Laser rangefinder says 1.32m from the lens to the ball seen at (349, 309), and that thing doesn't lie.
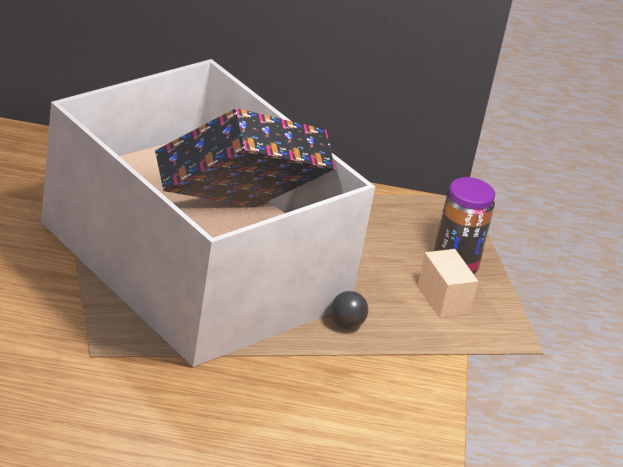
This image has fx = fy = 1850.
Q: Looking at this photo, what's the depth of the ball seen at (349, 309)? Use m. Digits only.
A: 1.32
